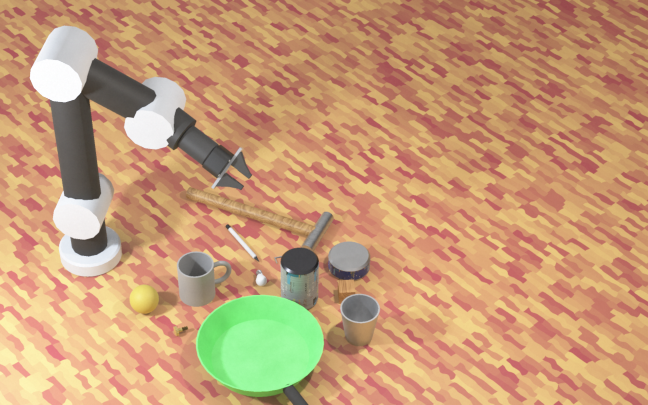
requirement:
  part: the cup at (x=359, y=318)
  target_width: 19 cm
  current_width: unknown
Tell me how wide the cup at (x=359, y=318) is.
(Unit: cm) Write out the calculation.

Distance from the camera ≈ 256.6 cm
Opposite edges: (342, 319), (376, 319)
Span in the image = 376 - 342 = 34 px
Focal length ≈ 1360 px
True span = distance from the camera * span in the image / focal length = 256.6 * 34 / 1360 = 6.4 cm
